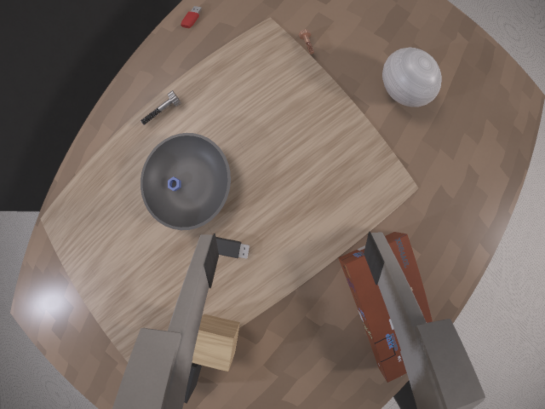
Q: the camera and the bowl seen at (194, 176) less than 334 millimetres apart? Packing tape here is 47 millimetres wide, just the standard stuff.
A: yep
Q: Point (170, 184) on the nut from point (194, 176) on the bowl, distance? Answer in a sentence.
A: Measured in 3D, the distance from point (170, 184) on the nut to point (194, 176) on the bowl is 27 millimetres.
